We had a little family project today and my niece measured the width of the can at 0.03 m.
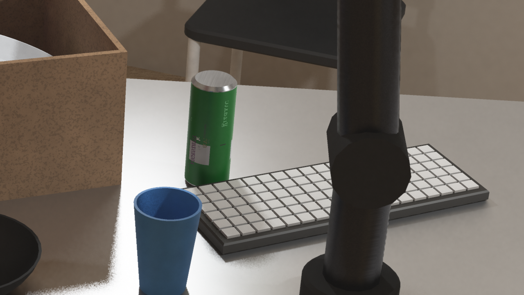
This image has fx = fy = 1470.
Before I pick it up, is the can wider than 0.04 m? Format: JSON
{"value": false}

